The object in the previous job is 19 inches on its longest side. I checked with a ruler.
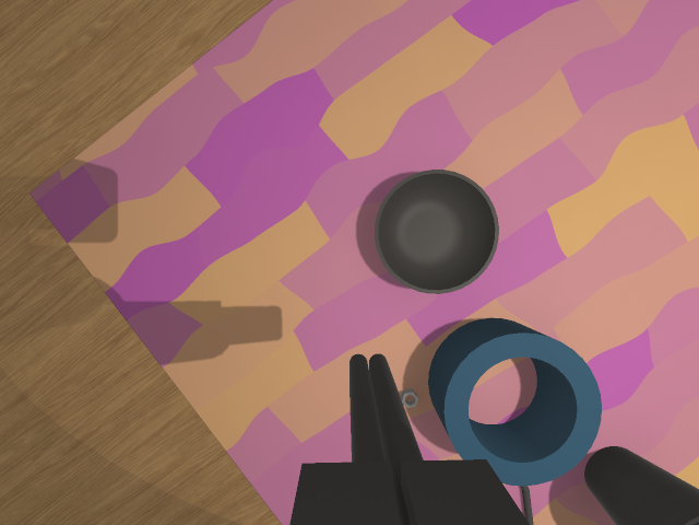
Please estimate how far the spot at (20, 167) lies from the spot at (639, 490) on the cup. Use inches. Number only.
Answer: 55.8
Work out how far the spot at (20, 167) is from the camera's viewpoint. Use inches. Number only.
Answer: 35.4
